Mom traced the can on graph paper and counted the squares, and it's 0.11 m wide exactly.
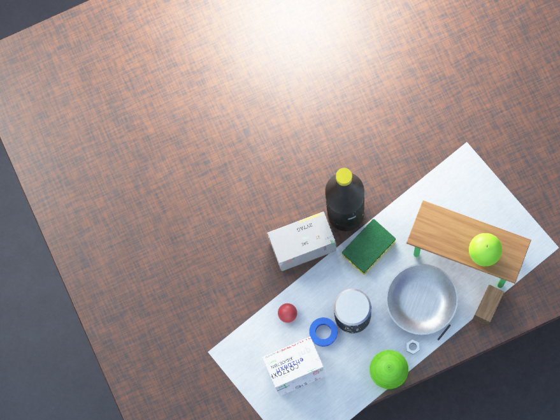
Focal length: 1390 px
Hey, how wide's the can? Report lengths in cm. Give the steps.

True size ≈ 11.0 cm (given)
So the width is 11.0 cm.
